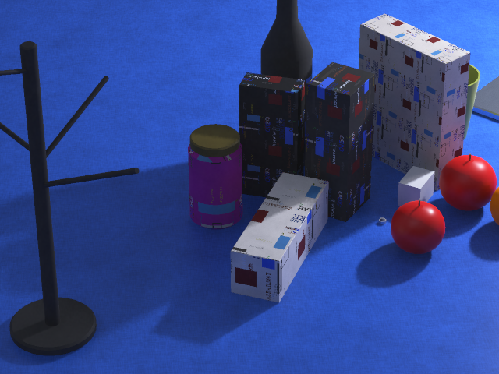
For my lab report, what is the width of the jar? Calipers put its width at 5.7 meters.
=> 5.7 meters can't be right. It looks like about 0.07 meters.
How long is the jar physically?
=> ~0.15 meters.
